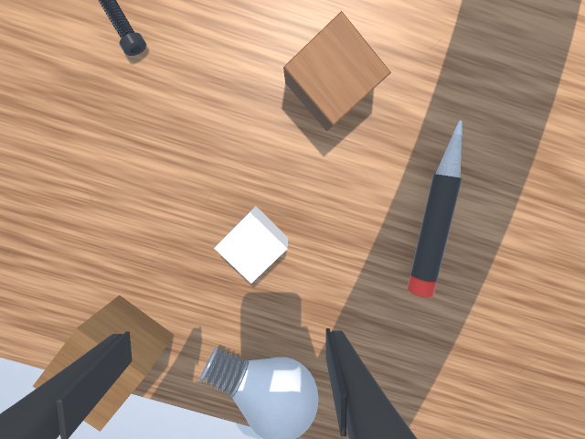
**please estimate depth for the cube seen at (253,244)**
21.8 centimetres.

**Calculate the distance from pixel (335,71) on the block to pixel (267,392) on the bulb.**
20.4 centimetres.

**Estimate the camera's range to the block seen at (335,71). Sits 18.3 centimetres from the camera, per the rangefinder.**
18.3 centimetres.

